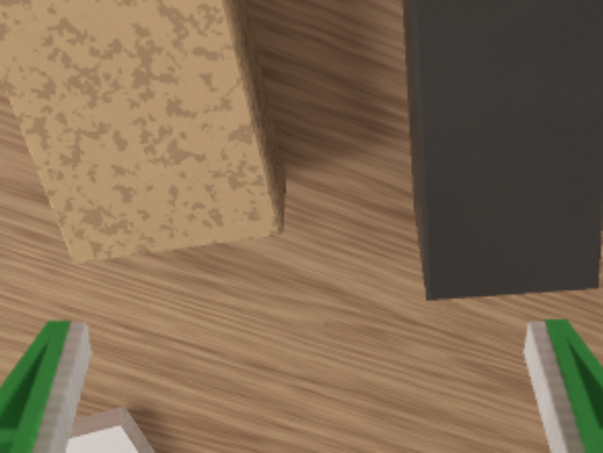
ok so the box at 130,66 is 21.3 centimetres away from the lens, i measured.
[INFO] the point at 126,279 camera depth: 28.2 centimetres
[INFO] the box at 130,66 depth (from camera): 21.3 centimetres
